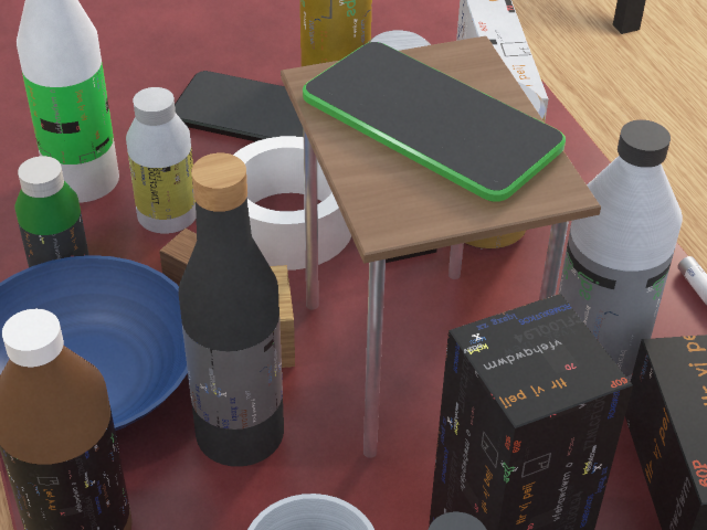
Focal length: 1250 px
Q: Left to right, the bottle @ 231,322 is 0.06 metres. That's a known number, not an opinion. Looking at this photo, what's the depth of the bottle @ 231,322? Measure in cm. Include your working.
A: Real size ≈ 6.0 cm (as stated)
Edge pixels: (182, 313), (279, 306)
Apparent size = √((279 − 182)² + (313 − 306)²) = 97 px
Depth = focal length × real size / apparent size = 1250 × 6.0 / 97 = 77.3 cm
